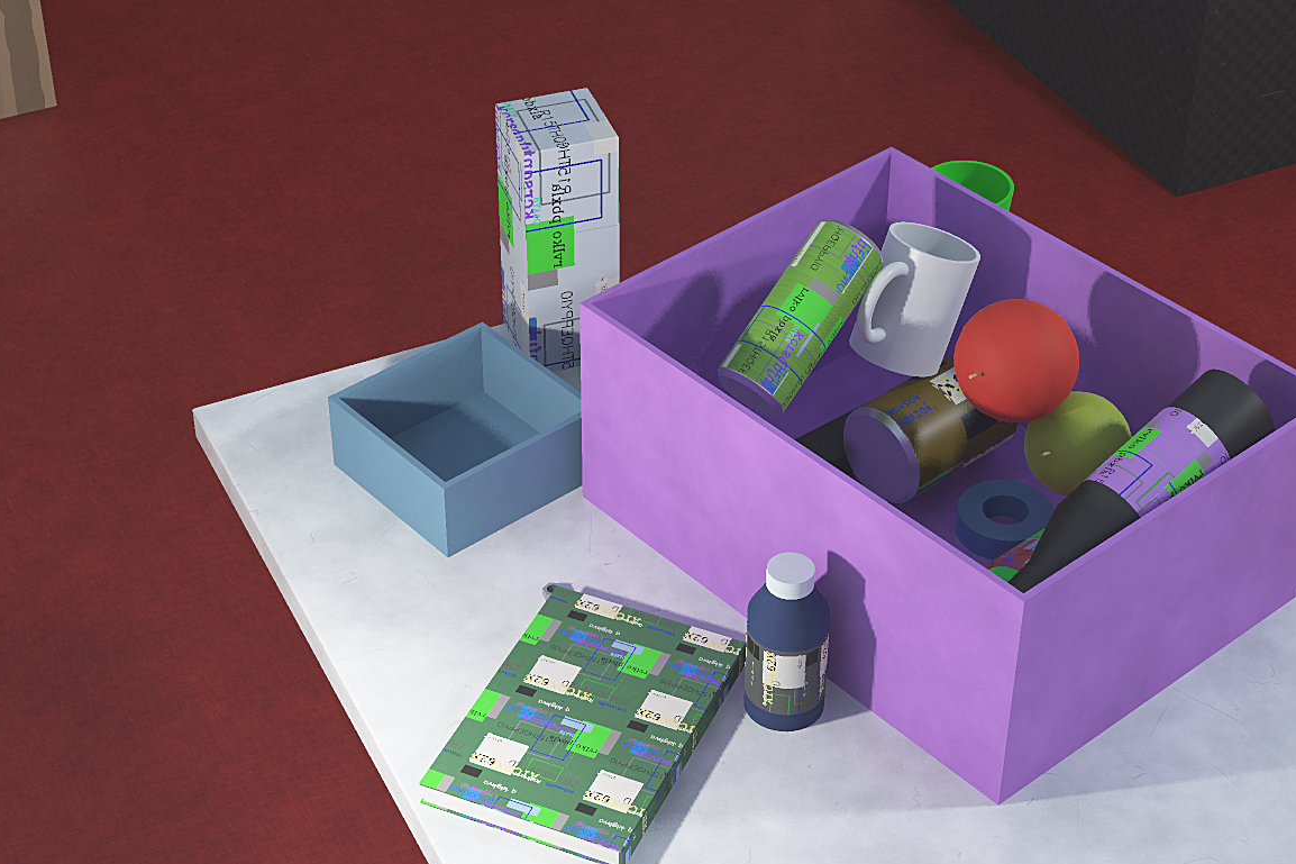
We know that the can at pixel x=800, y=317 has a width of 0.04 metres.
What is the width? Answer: 0.04 metres
